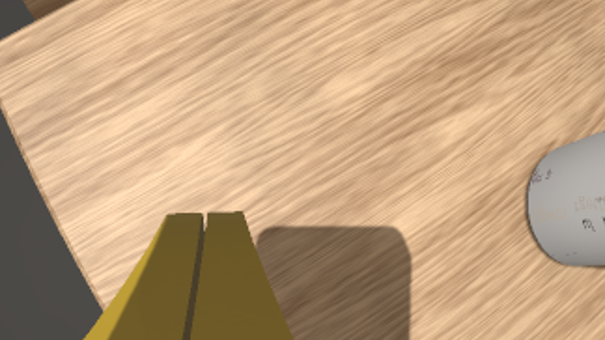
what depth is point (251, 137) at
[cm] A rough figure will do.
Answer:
Roughly 22 cm.
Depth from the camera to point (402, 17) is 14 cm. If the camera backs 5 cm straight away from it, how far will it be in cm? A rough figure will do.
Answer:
That comes to 19 cm.
